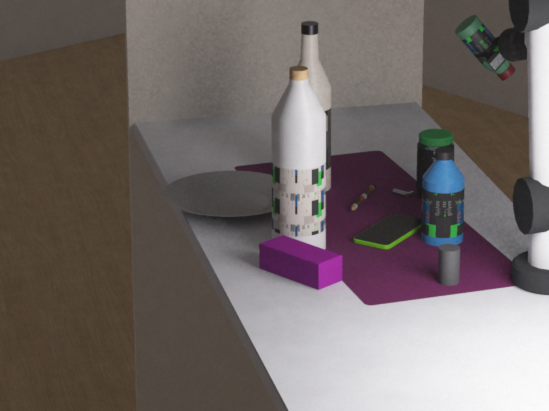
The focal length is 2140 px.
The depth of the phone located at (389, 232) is 3.58 metres.
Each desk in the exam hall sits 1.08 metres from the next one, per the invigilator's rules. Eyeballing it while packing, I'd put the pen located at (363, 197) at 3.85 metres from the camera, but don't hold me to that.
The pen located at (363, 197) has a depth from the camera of 3.74 metres.
